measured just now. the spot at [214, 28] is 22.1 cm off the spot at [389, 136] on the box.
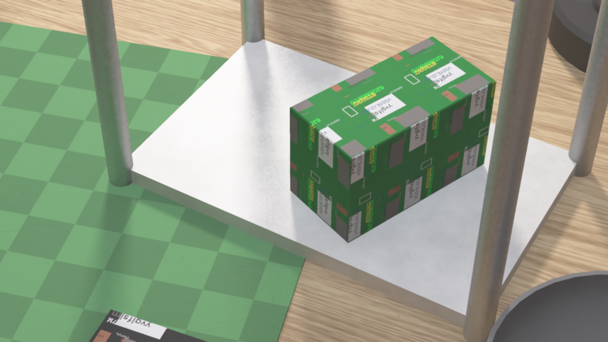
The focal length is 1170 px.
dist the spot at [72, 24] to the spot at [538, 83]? It comes to 38.9 cm.
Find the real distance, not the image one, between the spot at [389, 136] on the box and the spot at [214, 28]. The stated value is 22.1 cm.
